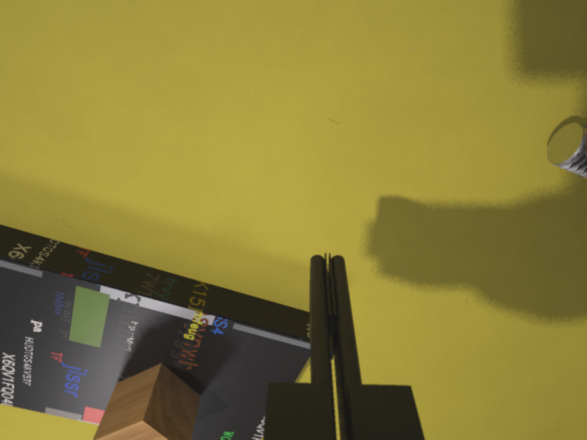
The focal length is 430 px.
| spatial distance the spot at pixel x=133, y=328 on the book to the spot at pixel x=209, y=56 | 15.7 cm |
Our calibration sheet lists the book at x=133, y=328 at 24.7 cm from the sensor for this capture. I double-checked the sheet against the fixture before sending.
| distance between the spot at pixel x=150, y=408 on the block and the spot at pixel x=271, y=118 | 17.2 cm |
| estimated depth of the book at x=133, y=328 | 24.7 cm |
